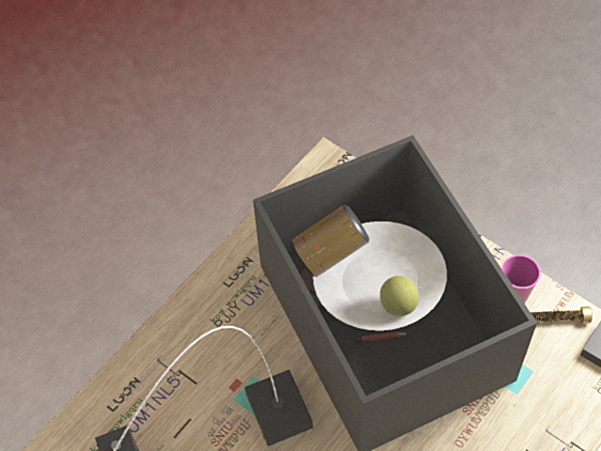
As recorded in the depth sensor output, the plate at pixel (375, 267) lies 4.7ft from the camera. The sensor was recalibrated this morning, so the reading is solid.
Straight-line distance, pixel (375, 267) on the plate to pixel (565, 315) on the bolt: 0.9ft.
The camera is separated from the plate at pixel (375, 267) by 4.7ft.
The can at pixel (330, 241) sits 4.5ft from the camera.
